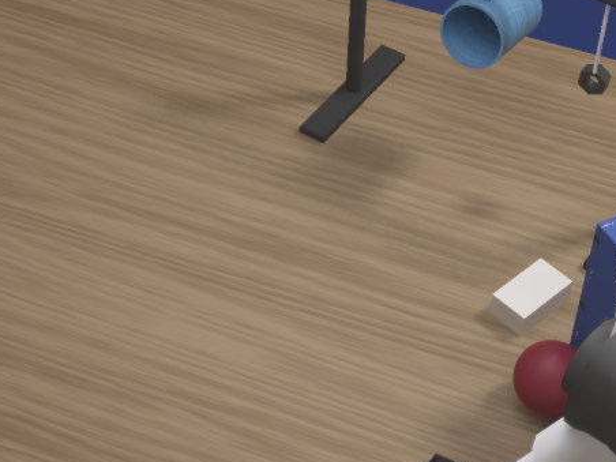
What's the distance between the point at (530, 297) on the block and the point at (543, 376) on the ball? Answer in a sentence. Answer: That's roughly 12 cm.
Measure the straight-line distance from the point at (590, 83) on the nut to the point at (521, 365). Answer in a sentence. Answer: They're about 29 cm apart.
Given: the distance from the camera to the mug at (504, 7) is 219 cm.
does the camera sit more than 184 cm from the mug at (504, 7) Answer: yes
